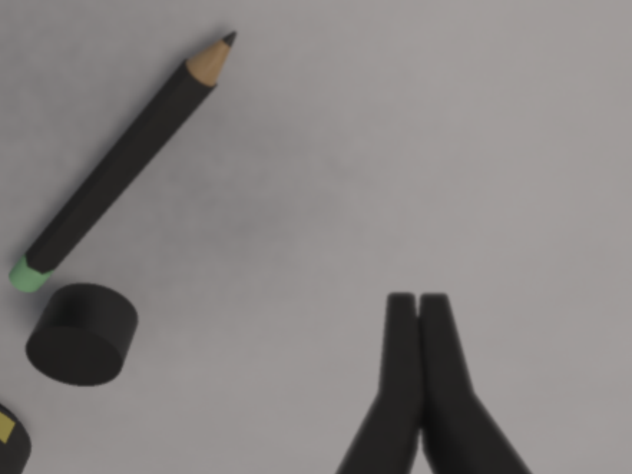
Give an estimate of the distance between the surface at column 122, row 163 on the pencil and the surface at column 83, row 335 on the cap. 0.06 m.
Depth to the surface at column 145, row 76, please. 0.151 m.
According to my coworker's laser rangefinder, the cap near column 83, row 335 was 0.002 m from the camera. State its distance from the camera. About 0.184 m, going by the photo. Is 0.002 m a typo?
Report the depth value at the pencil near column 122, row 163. 0.157 m.
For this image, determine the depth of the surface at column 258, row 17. 0.14 m.
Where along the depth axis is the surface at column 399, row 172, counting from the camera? 0.166 m.
